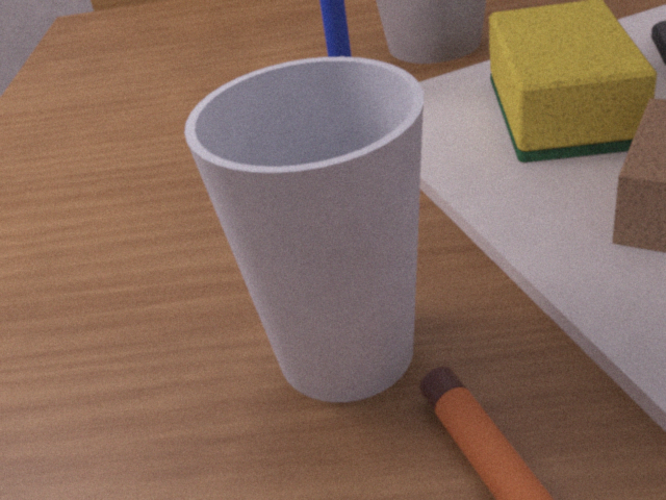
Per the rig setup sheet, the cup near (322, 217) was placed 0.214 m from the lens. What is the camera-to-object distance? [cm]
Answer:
21.4 cm.
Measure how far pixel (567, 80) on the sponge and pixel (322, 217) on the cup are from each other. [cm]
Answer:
17.4 cm.
